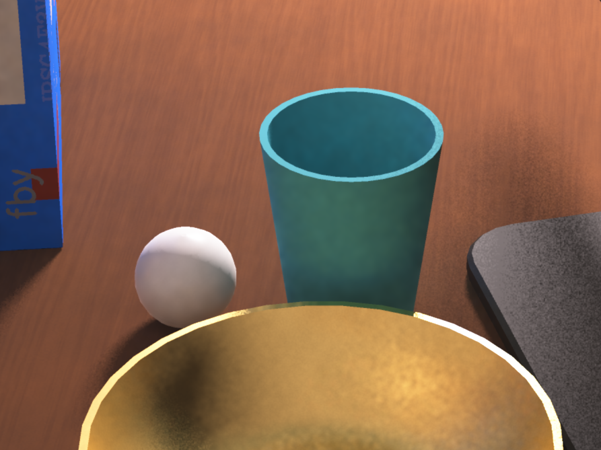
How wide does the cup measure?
6.2 cm
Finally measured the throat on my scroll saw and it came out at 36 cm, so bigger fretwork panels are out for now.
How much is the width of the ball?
3.9 cm
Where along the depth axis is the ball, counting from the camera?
96.3 cm
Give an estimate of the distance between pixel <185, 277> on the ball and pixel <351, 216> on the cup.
7.4 cm
